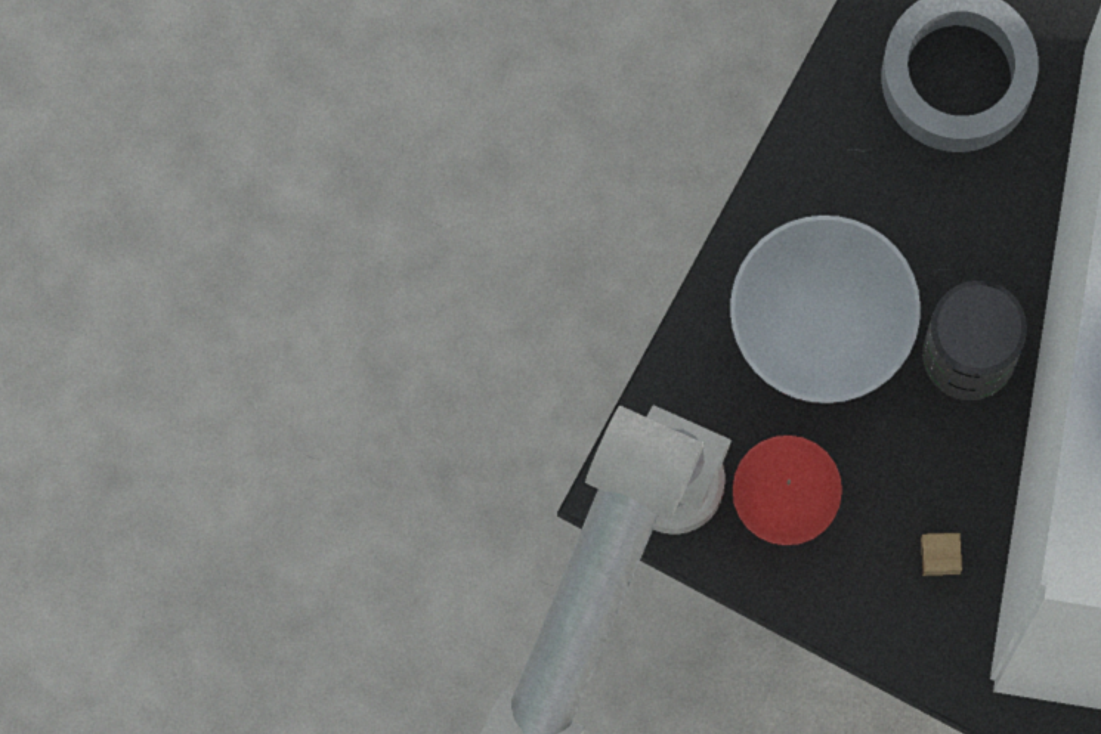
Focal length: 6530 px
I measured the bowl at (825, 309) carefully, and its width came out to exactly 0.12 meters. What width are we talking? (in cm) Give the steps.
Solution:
True size ≈ 12.0 cm, as given
So the width is 12.0 cm.
